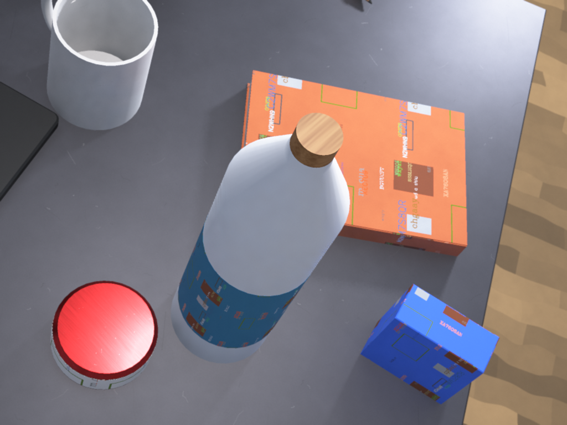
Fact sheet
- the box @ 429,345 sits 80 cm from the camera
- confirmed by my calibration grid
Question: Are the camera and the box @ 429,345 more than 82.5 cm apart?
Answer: Nope.

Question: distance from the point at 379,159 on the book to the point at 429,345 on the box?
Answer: 20.8 cm.

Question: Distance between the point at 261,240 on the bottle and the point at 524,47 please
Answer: 54.8 cm.

